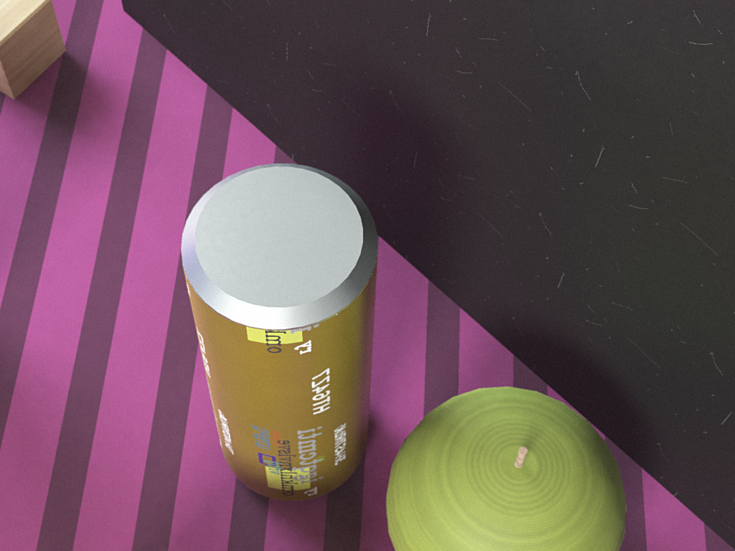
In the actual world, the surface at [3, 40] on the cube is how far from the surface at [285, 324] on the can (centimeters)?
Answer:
24.3 centimeters
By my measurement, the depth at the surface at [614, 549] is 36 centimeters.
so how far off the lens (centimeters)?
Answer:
36 centimeters
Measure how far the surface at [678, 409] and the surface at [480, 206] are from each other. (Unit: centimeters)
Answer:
9 centimeters
